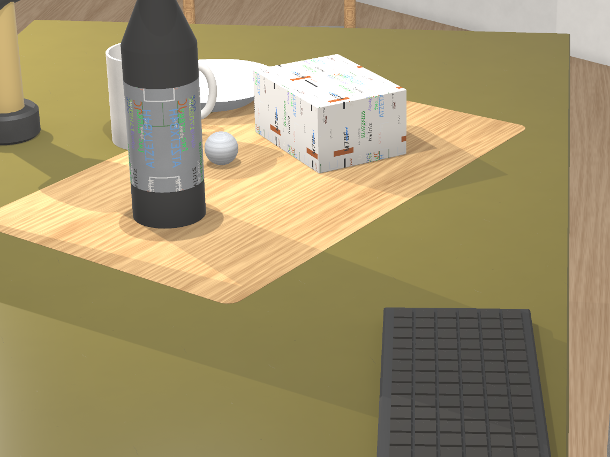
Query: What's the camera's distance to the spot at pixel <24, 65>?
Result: 209 cm.
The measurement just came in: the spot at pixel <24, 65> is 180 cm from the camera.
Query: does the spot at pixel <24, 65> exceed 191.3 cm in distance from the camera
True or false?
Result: False.
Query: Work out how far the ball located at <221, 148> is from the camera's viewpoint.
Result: 147.6 cm.
